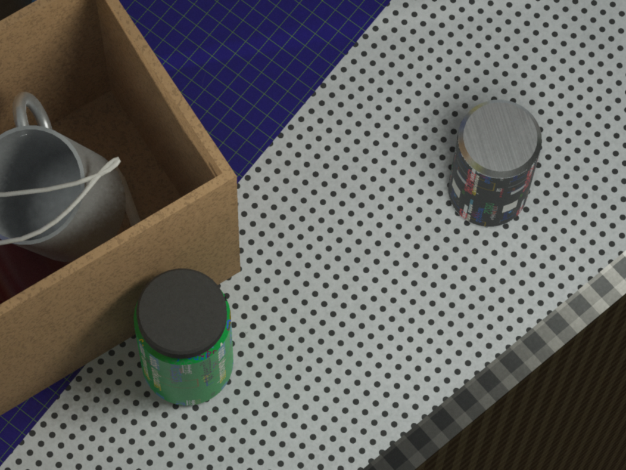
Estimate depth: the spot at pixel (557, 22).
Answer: approx. 2.09 m
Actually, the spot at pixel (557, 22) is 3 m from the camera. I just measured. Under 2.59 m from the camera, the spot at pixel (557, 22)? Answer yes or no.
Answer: no
